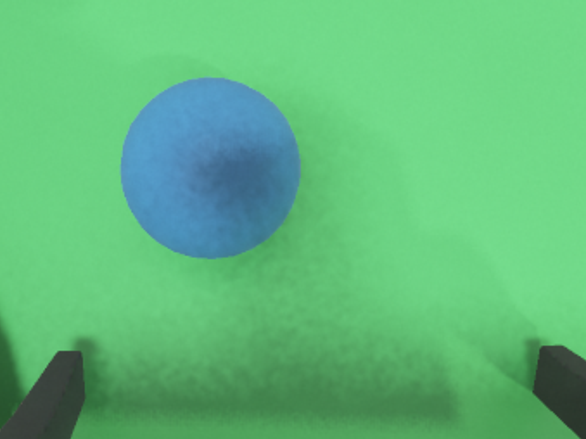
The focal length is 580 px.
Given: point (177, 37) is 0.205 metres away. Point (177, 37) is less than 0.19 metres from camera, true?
No.
